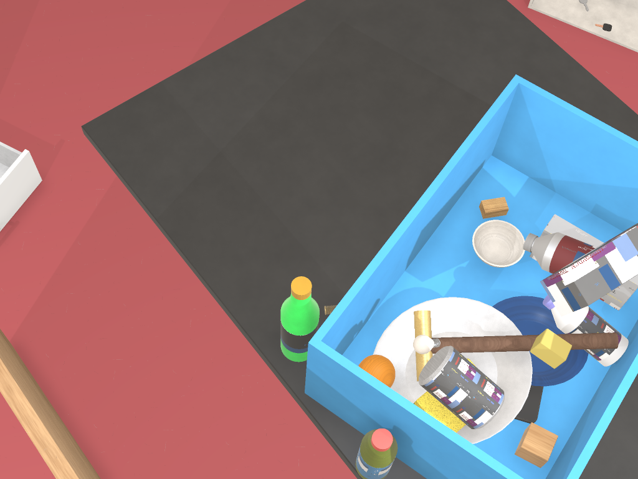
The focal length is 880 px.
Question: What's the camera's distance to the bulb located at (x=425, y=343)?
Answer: about 1.34 m

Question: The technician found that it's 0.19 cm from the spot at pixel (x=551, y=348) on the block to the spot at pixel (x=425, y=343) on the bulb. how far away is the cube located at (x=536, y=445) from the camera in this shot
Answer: about 1.35 m

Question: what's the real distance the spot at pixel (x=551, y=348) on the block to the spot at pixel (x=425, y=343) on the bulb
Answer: That 0.19 cm doesn't fit this picture. I'd estimate 0.19 m.

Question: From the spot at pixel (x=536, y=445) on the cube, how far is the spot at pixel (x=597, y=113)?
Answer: about 0.71 m

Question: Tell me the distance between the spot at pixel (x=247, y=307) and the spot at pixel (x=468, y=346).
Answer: about 0.38 m

